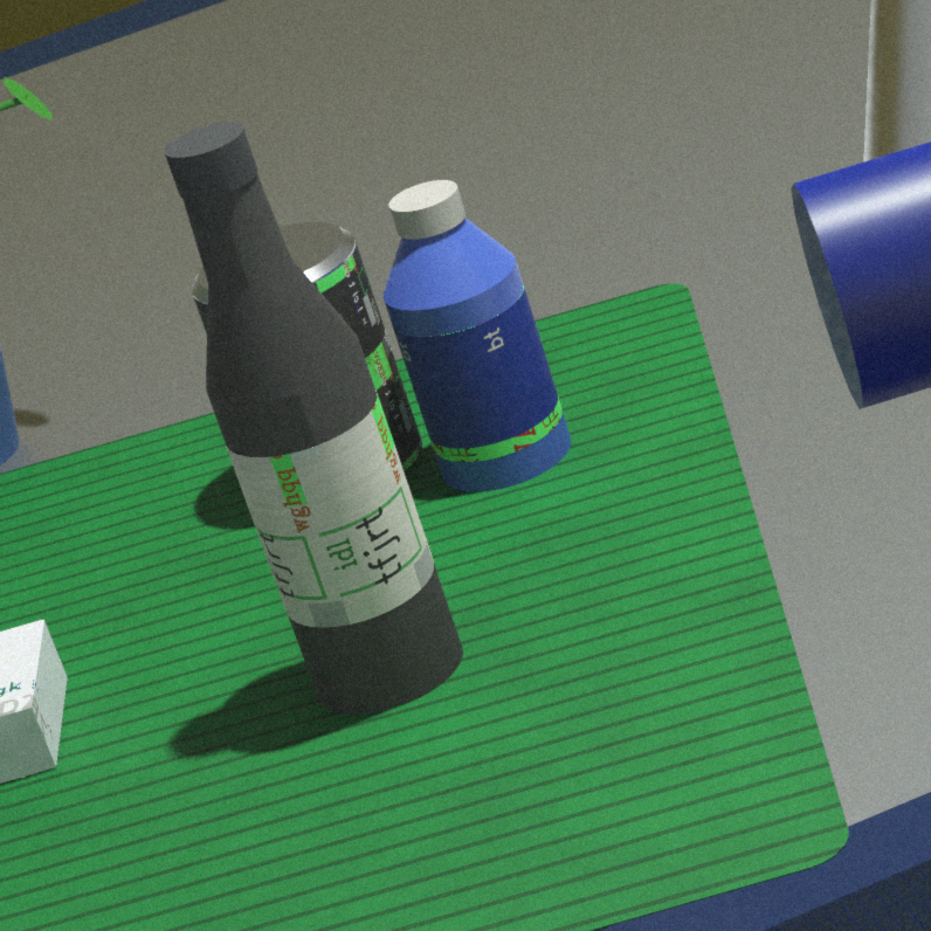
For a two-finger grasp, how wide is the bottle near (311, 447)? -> Approximately 5.9 cm.
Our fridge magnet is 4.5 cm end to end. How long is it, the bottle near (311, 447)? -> Approximately 23.6 cm.
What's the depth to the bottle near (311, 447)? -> Approximately 116.4 cm.
